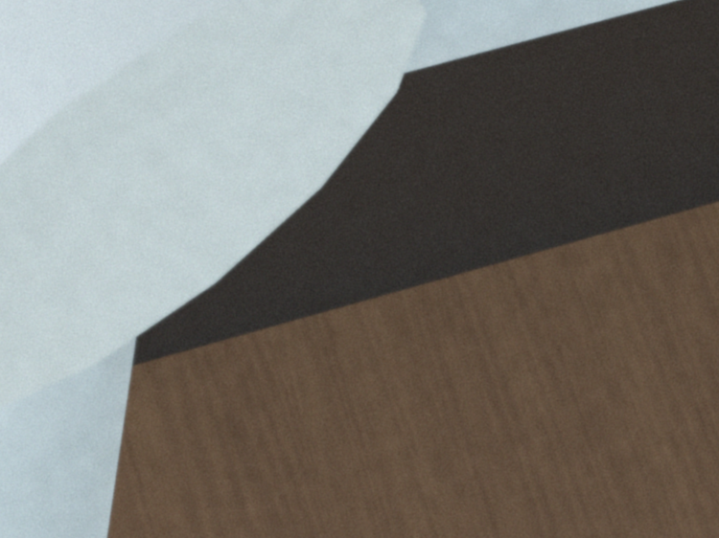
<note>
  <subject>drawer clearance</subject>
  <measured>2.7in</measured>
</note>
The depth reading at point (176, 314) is 68.4in.
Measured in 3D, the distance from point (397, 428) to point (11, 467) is 48.5in.
